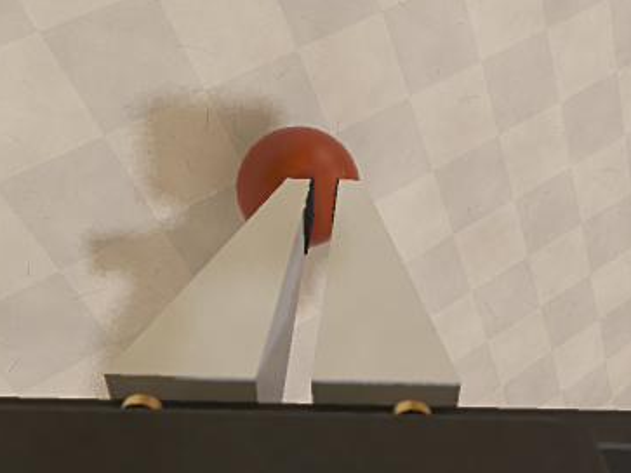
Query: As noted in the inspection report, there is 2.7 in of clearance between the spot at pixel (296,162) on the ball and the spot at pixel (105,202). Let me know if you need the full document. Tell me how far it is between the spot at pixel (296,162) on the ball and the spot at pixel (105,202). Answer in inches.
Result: 2.7 in
